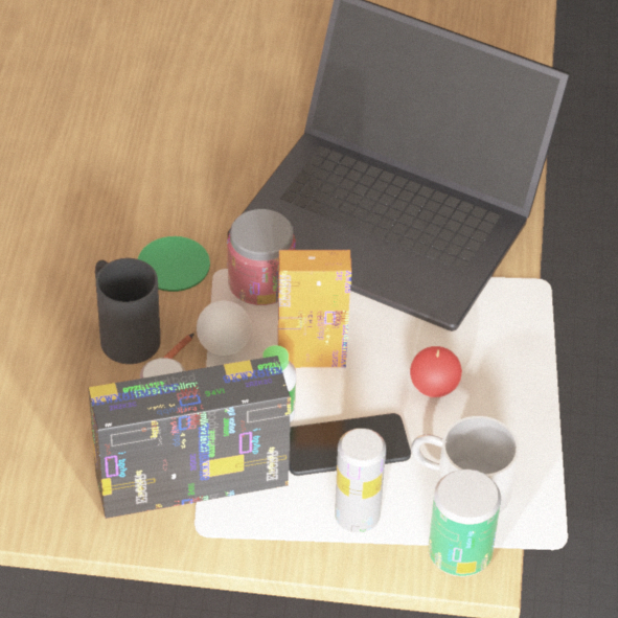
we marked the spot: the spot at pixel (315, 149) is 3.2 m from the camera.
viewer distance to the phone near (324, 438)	2.8 m
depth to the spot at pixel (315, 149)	3.2 m
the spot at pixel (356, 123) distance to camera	3.2 m
